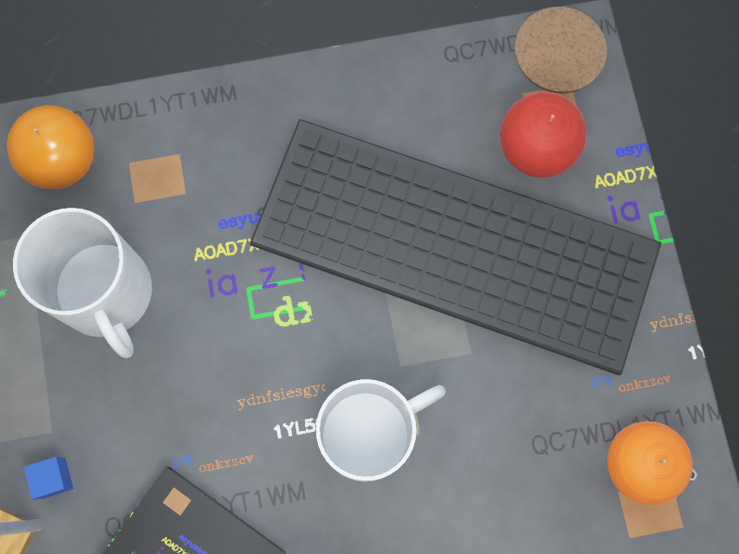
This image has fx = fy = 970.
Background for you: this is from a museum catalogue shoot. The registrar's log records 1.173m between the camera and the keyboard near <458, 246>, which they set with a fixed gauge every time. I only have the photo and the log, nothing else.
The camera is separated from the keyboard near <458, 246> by 1.173m.
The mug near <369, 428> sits 1.141m from the camera.
